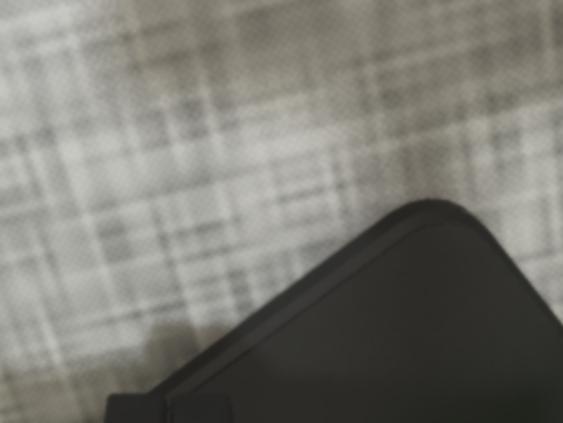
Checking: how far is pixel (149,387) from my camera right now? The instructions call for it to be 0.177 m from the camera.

Around 0.142 m

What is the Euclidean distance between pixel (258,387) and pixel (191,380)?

Around 0.012 m

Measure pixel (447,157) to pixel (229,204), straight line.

Around 0.038 m

